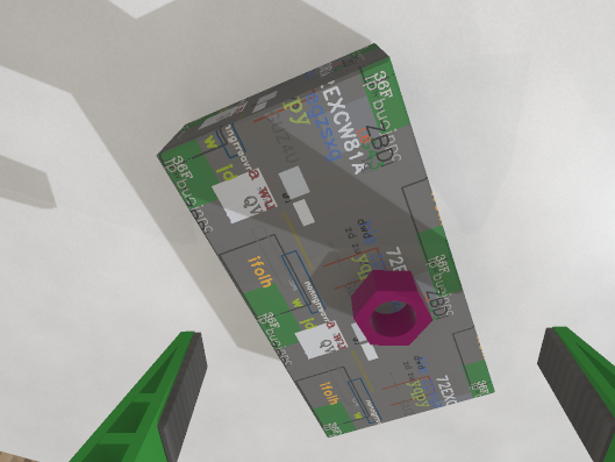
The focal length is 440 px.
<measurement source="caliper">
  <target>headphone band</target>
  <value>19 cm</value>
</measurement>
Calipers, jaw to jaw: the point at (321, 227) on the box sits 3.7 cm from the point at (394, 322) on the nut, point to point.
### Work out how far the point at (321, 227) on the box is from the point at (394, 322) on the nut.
3.7 cm

